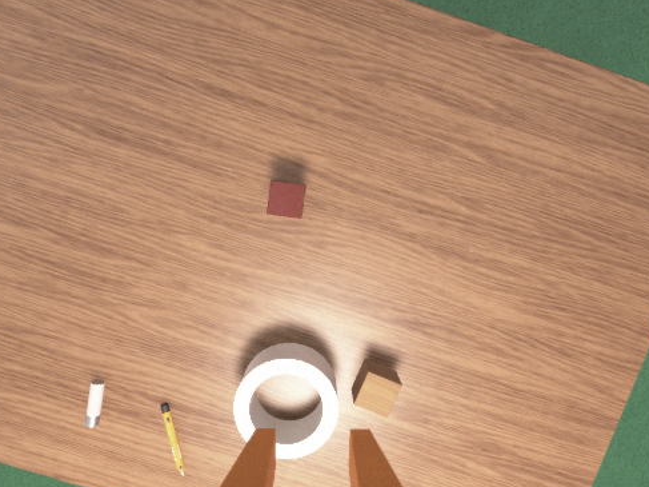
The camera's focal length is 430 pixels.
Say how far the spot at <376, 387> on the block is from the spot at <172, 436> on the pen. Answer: The distance is about 0.237 m.
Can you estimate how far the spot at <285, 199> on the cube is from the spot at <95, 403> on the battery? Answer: ~0.31 m
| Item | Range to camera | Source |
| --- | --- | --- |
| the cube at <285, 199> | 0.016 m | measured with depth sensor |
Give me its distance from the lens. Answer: That 0.016 m doesn't fit this picture. I'd estimate 0.433 m.
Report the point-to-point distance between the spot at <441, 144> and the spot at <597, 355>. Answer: My estimate is 0.297 m.
